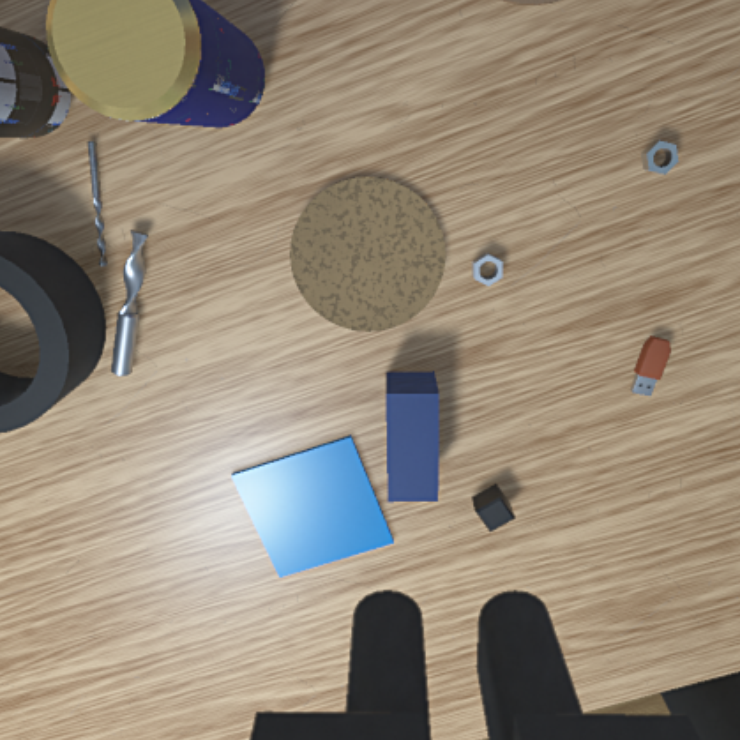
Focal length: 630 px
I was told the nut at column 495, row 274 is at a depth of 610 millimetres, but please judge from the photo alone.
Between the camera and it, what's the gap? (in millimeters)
362
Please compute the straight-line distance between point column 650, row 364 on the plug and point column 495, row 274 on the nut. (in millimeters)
109
